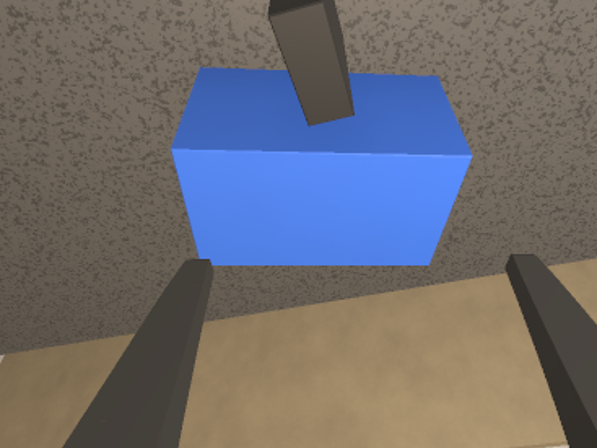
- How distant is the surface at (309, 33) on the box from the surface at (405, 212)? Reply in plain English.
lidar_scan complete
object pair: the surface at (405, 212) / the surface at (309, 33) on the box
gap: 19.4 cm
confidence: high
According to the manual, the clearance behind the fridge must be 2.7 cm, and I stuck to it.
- As the crow flies, the surface at (309, 33) on the box to the surface at (405, 212) is 19.4 cm.
